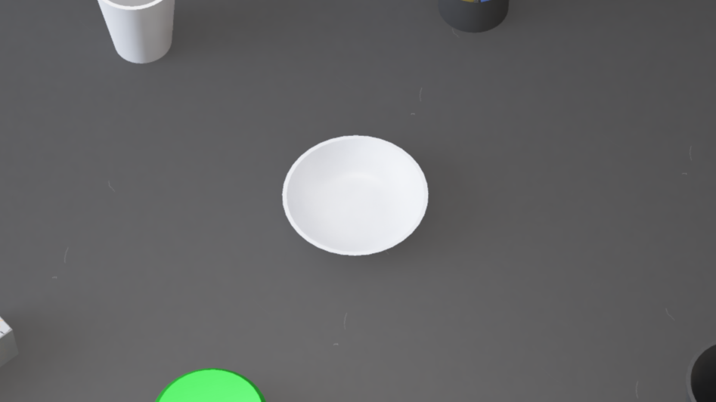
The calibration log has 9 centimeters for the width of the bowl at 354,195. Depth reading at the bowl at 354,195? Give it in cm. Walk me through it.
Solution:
True span ~ 9.0 cm, as given
Edges: (283, 195), (427, 195)
Apparent span = 427 - 283 = 144 px
Focal length ~ 2110 px
Distance from the camera = focal length * true span / apparent span = 2110 * 9.0 / 144 = 131.9 cm
